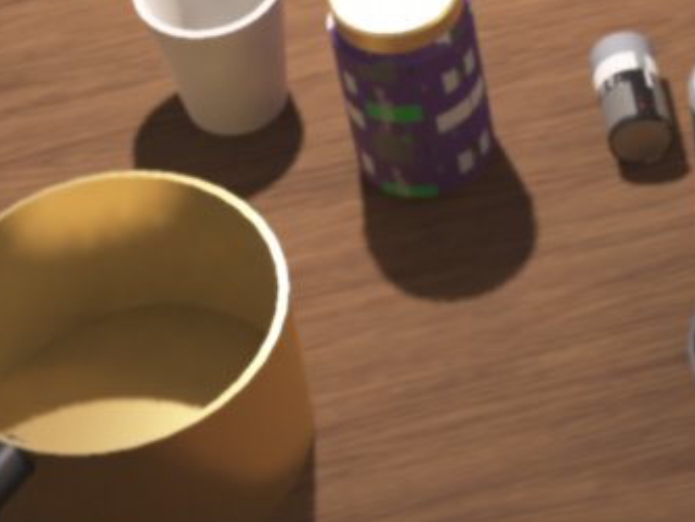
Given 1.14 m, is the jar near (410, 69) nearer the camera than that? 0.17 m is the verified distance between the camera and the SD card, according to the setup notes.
No

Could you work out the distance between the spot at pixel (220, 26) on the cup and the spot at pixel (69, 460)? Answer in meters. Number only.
0.34

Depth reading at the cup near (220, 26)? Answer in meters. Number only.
1.93

